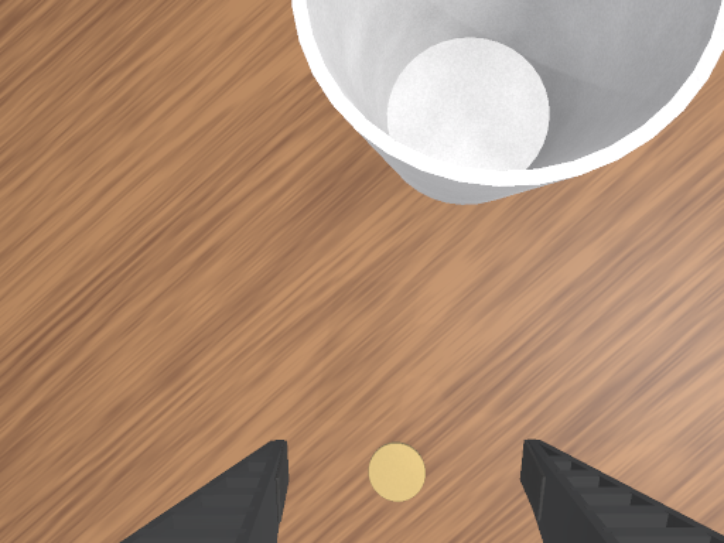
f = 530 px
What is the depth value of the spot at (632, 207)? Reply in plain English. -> The camera depth at the spot at (632, 207) is 180 millimeters.
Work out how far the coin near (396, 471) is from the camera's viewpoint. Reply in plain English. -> Seen from the camera, the coin near (396, 471) lies at a depth of 179 millimeters.
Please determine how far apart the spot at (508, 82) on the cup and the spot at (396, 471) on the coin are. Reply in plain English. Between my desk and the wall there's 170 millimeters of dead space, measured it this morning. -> The vector from the spot at (508, 82) on the cup to the spot at (396, 471) on the coin has a length of 138 millimeters.
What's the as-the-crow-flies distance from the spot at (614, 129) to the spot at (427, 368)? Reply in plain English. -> The straight-line distance between the spot at (614, 129) and the spot at (427, 368) is 97 millimeters.
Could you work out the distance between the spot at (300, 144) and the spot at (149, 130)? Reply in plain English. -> In the real scene, the spot at (300, 144) and the spot at (149, 130) are separated by 58 millimeters, point to point.
